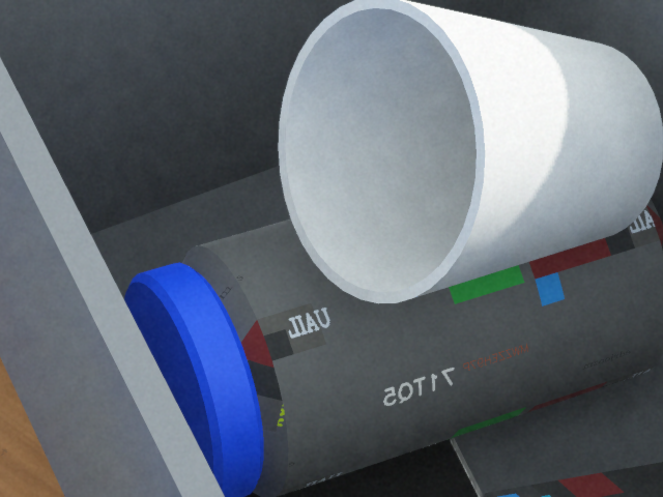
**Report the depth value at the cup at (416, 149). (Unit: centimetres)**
around 61.4 centimeters

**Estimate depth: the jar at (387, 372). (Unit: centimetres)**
around 60.7 centimeters

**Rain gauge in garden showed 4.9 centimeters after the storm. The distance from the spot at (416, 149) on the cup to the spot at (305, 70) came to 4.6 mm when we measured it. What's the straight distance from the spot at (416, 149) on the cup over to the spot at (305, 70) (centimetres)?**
About 4.6 centimeters, going by the photo. Is 4.6 mm a typo?

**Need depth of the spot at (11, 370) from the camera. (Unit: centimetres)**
around 68 centimeters

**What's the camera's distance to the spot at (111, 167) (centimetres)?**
around 69.9 centimeters

